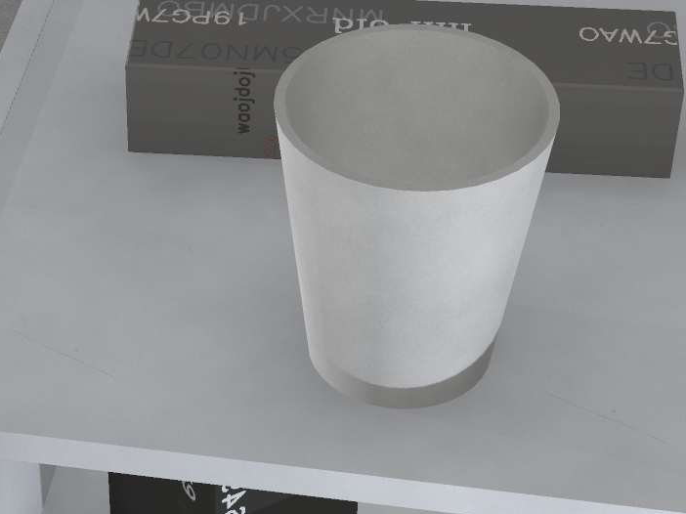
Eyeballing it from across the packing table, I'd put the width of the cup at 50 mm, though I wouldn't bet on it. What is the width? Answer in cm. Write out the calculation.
Depth ≈ 63.8 cm
Edges: (284, 178), (521, 247)
Span in the image = √((521 - 284)² + (247 - 178)²) = 247 px
Focal length ≈ 2290 px
Actual span = depth · span in the image / focal length = 63.8 · 247 / 2290 = 6.9 cm
